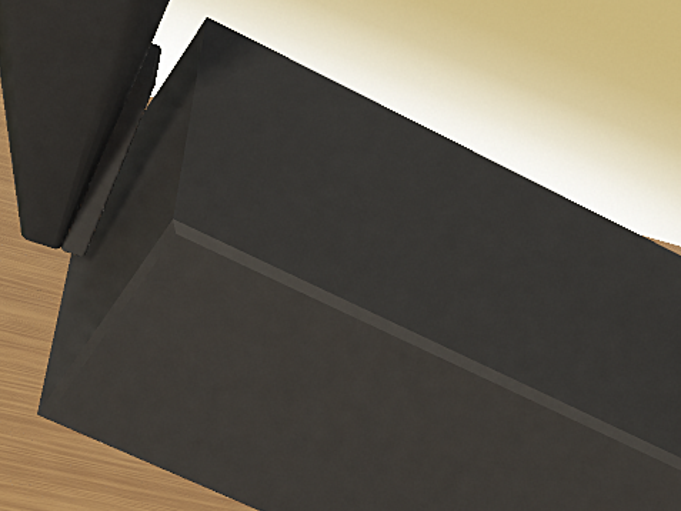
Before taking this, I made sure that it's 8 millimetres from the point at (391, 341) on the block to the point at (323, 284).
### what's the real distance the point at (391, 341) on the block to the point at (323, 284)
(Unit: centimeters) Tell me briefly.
From what you told me, 0.8 cm.

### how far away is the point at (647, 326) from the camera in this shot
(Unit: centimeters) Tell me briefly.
23.7 cm.

